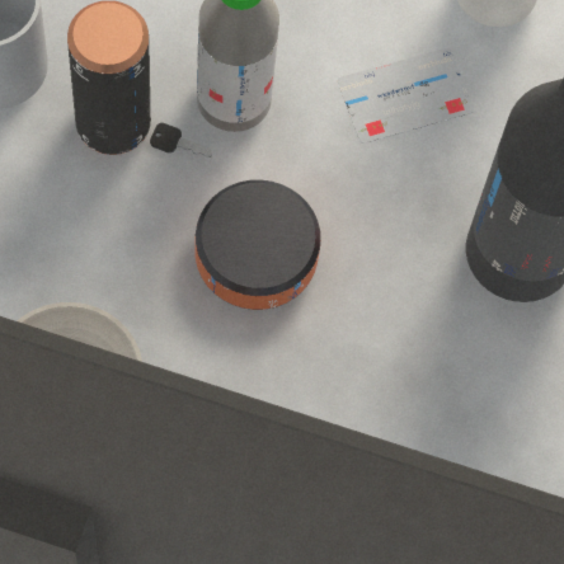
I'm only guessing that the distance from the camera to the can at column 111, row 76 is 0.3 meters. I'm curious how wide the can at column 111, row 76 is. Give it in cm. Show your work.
Distance from the camera ≈ 136.6 cm
Endpoints: (71, 78), (148, 76)
Size in pixels = √((148 - 71)² + (78 - 76)²) = 77 px
Focal length ≈ 2070 px
True size = distance from the camera · size in pixels / focal length = 136.6 · 77 / 2070 = 5.1 cm
